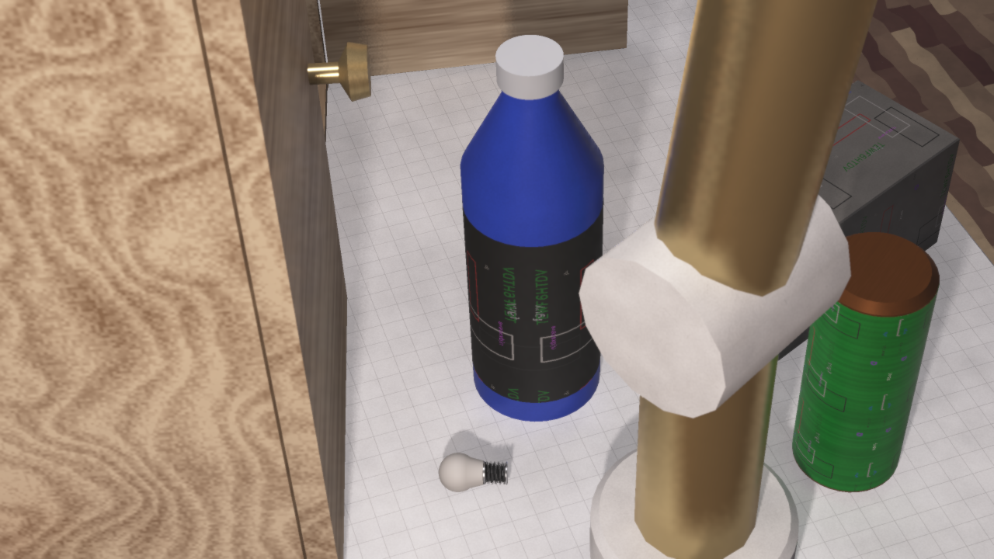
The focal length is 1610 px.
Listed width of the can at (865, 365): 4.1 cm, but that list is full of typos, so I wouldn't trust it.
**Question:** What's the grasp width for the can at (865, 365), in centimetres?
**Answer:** 5.2 cm.

